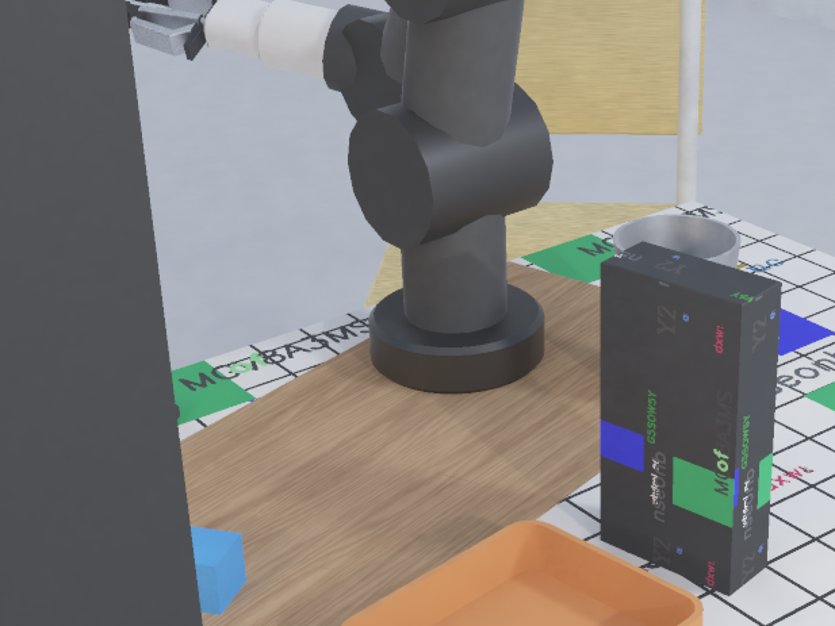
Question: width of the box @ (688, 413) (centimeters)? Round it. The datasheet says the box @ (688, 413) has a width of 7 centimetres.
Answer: 7 centimetres

